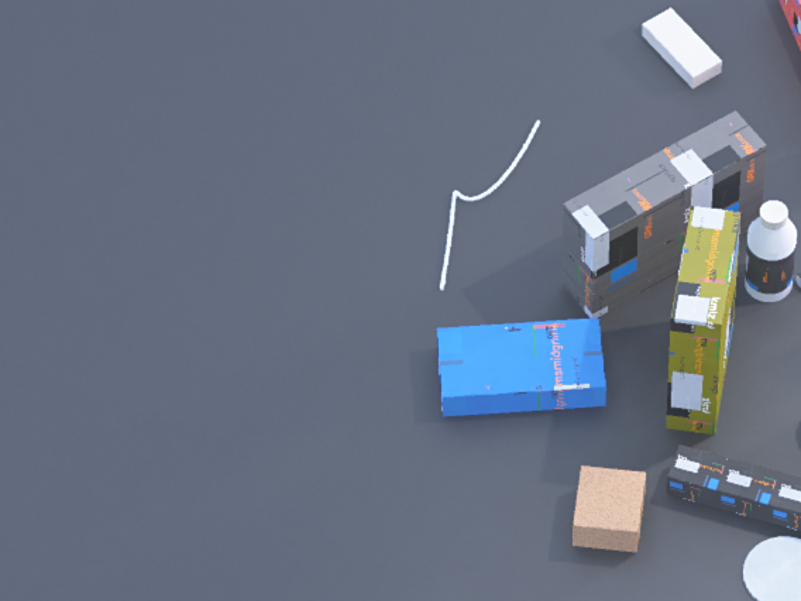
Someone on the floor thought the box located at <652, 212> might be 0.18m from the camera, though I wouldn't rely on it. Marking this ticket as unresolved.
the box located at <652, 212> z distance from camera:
4.3m
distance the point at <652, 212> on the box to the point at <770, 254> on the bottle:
0.14m
